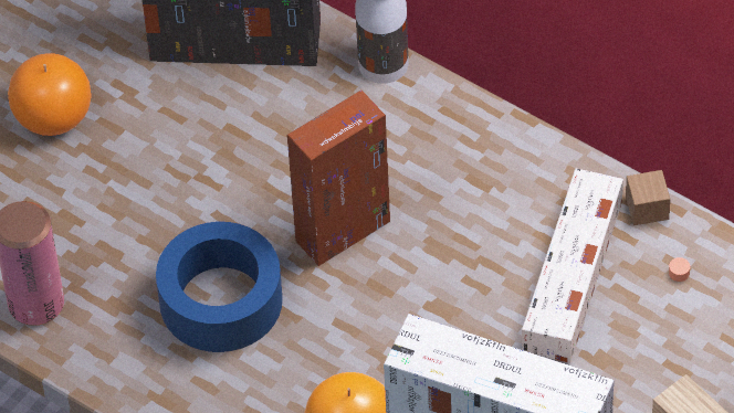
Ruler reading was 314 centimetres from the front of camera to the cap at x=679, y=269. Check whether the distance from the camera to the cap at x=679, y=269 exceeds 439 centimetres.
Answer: no
